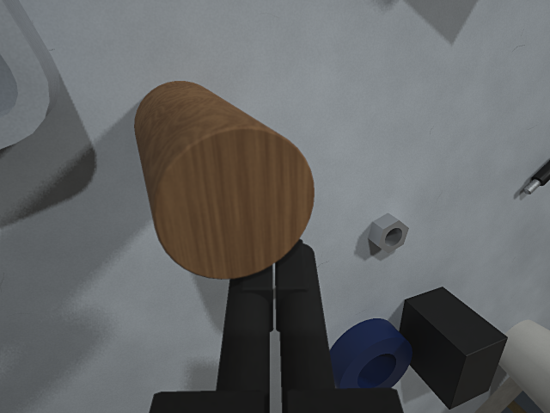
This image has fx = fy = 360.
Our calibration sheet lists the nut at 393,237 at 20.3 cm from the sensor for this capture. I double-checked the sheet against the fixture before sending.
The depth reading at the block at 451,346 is 20.6 cm.
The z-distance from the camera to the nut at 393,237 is 20.3 cm.
